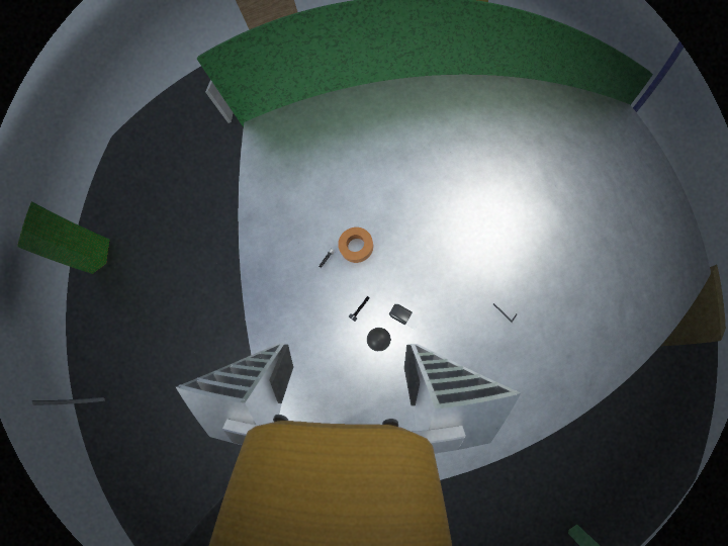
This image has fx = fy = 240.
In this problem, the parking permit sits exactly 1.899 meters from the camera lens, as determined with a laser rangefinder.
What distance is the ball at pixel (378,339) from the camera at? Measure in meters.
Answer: Around 0.364 meters.
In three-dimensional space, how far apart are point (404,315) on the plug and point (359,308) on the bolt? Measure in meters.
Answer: They're about 0.077 meters apart.
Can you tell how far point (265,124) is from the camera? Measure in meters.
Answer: 0.564 meters, roughly.
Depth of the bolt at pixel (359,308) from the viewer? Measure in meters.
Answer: 0.407 meters.
